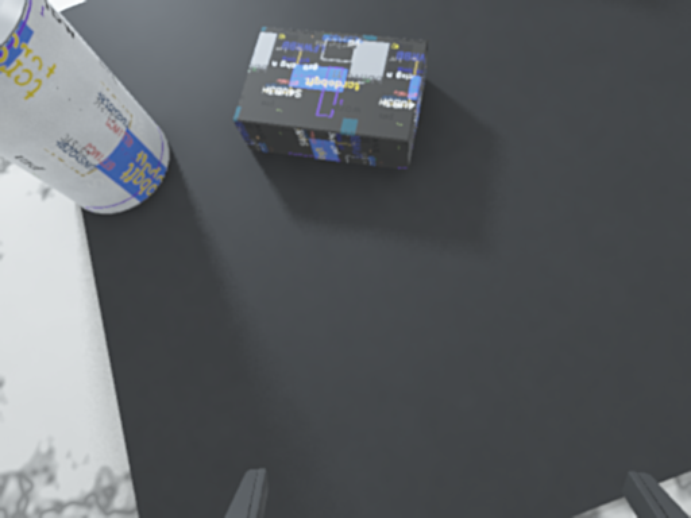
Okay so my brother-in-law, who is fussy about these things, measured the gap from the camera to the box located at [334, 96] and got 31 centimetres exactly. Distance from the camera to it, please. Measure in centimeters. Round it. 31
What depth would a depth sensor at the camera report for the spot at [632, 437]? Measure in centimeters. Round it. 26
